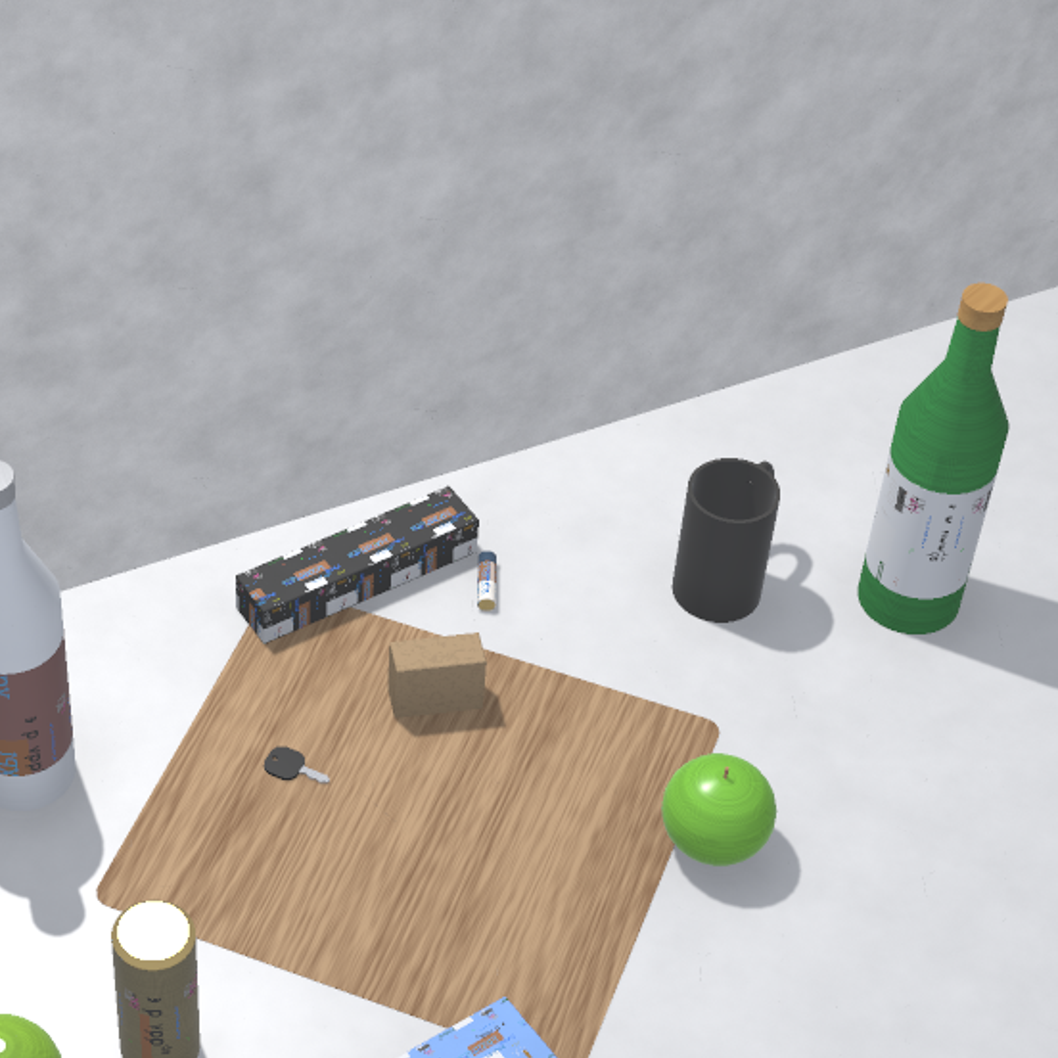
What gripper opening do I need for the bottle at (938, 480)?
Roughly 0.07 m

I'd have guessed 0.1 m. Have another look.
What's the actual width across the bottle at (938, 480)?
Roughly 0.07 m

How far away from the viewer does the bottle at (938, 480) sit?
Roughly 1.89 m

